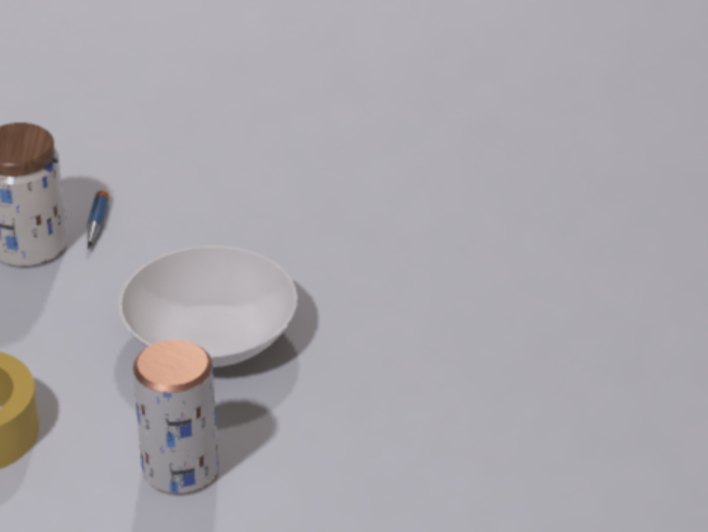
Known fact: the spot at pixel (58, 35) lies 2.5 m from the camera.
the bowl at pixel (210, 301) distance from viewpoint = 2.1 m
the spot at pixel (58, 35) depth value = 2.5 m
